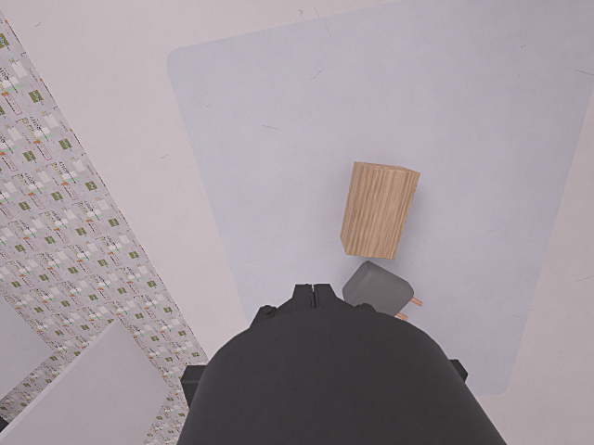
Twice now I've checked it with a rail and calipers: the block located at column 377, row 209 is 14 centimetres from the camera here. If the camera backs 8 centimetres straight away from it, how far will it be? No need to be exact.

22 centimetres

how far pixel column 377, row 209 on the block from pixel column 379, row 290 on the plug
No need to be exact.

7 centimetres

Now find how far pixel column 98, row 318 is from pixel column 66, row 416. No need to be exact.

50 centimetres

